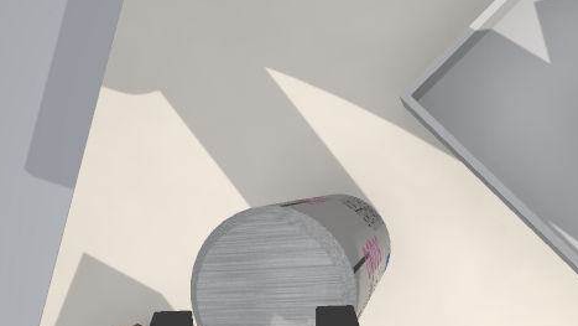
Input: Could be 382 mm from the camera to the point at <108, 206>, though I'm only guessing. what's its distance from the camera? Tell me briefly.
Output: About 333 mm.
